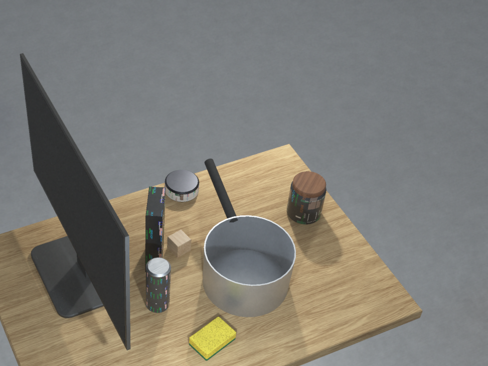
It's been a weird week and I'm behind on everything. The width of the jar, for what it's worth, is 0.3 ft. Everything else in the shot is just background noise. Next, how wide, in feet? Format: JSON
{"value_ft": 0.3}
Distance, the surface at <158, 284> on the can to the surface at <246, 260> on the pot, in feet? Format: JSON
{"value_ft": 1}
